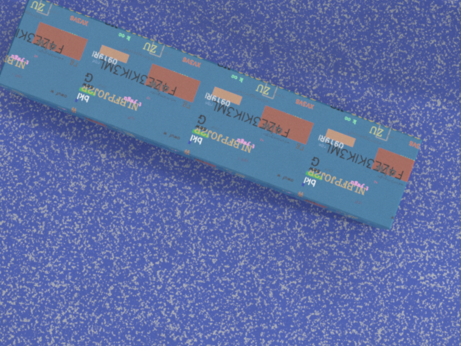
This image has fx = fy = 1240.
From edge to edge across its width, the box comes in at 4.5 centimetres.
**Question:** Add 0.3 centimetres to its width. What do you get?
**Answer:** 4.8 centimetres

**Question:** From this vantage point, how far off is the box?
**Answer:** about 57 centimetres

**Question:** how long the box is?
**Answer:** about 19.2 centimetres

